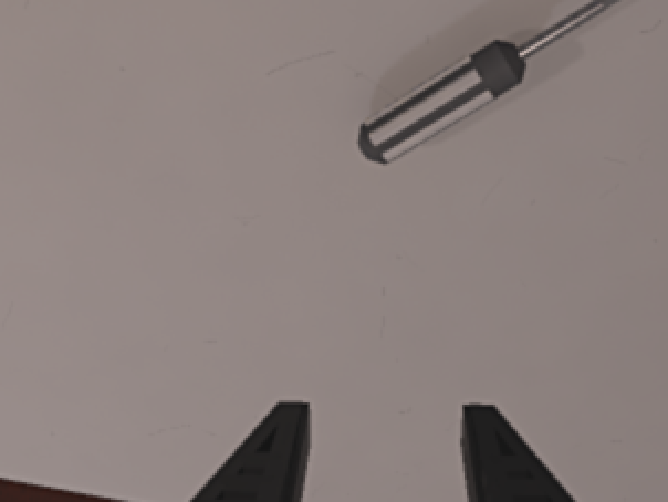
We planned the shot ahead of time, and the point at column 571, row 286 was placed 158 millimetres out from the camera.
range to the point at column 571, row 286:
158 millimetres.
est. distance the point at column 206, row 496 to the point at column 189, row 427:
125 millimetres.
